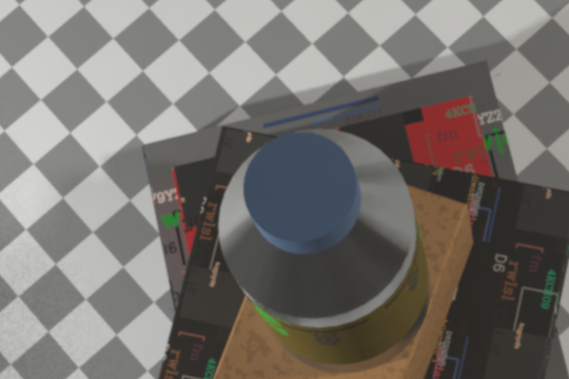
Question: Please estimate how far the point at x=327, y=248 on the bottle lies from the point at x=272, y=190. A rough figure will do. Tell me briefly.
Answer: Roughly 0.02 m.

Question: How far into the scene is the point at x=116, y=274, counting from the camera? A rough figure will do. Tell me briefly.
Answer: It's roughly 0.75 m from the lens.

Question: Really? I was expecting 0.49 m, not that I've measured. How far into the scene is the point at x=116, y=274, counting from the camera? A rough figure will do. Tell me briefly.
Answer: The depth is 0.75 m.

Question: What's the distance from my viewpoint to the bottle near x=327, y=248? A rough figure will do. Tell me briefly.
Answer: About 0.51 m.

